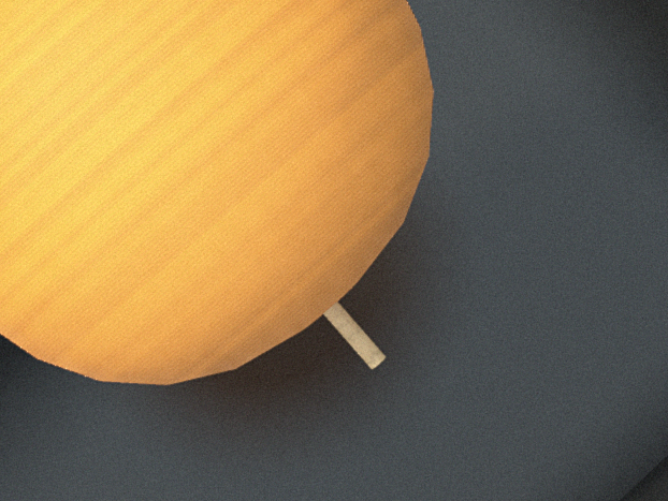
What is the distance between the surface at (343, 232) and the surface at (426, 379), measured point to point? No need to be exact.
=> 12 cm
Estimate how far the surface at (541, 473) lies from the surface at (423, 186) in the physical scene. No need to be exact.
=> 5 cm
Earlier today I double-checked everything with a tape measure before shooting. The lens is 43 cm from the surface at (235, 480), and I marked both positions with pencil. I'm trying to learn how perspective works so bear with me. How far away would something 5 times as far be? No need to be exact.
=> 215 cm
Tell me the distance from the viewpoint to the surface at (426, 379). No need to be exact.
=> 43 cm
